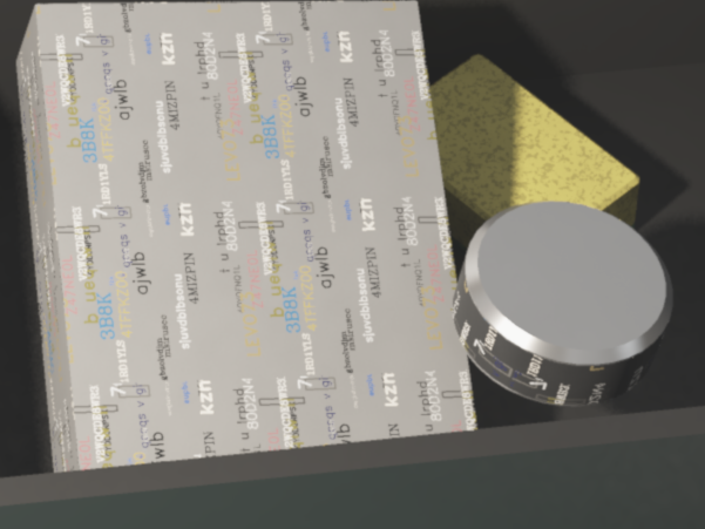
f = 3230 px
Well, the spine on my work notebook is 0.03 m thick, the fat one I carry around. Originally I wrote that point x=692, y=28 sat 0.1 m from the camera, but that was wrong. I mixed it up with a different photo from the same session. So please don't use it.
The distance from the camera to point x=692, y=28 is 1.5 m.
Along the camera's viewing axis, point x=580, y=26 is 1.5 m out.
